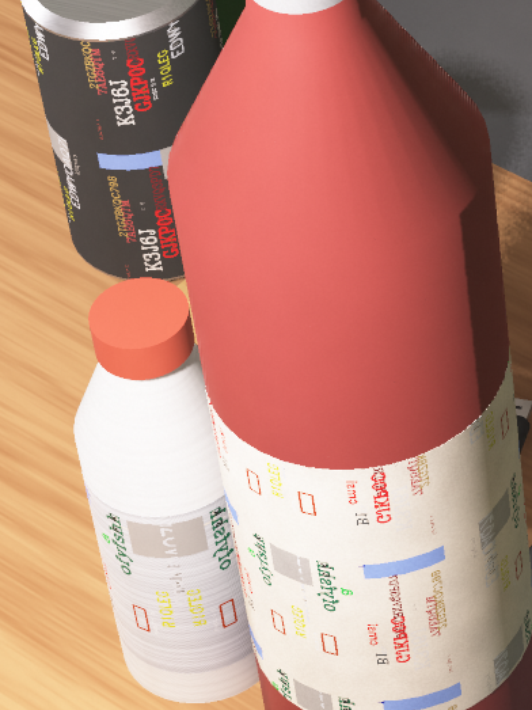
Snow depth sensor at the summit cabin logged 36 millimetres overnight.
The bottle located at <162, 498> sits 1039 millimetres from the camera.
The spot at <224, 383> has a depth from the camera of 960 millimetres.
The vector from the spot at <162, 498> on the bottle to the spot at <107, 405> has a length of 33 millimetres.
